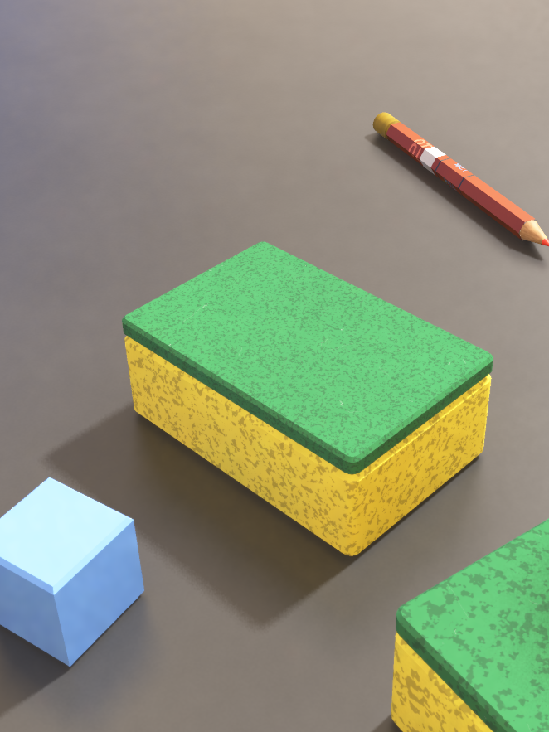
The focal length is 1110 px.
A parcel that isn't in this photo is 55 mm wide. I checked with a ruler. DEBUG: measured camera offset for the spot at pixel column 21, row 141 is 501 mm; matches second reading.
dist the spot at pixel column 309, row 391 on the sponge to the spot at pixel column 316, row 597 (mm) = 53
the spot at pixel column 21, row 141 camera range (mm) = 501
